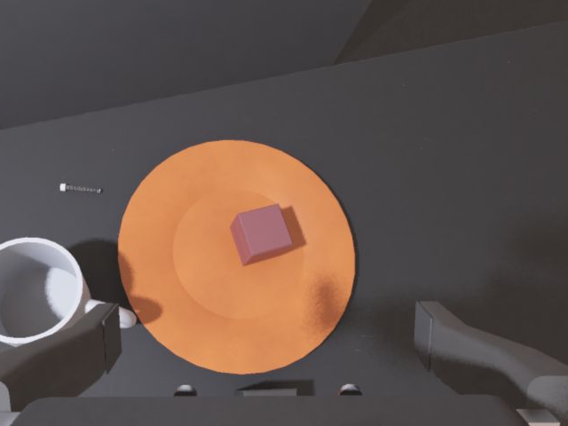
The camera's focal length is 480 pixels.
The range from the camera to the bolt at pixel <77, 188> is 40.1 cm.
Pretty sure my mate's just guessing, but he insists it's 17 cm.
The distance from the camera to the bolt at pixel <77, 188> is 40.1 cm.
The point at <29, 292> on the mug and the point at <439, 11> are 151.8 cm apart.
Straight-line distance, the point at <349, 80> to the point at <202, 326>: 30.7 cm.
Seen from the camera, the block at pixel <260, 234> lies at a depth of 39.5 cm.
